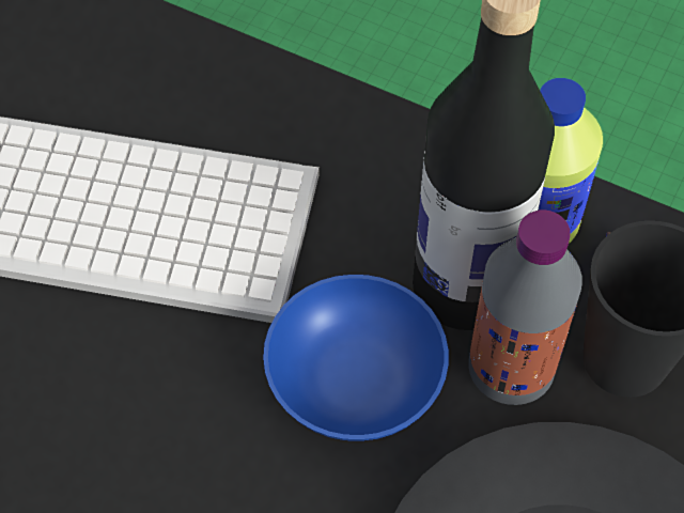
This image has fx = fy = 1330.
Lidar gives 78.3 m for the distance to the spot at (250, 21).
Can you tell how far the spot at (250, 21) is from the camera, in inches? Roughly 78.3 in. The 78.3 m figure must have the wrong number or unit.
